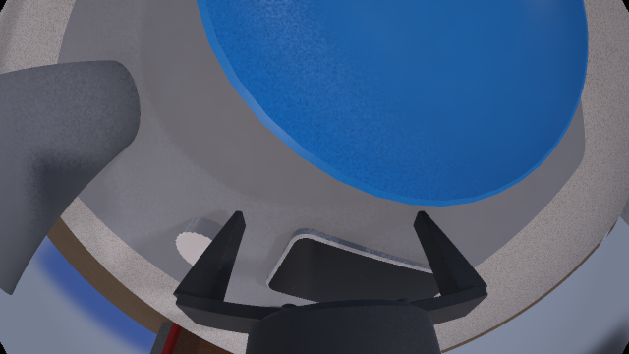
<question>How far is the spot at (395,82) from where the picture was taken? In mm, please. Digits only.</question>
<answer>85</answer>
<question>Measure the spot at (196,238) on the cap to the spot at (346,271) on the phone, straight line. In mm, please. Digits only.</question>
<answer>103</answer>
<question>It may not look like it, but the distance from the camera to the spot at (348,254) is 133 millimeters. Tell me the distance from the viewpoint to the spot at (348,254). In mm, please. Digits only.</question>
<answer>133</answer>
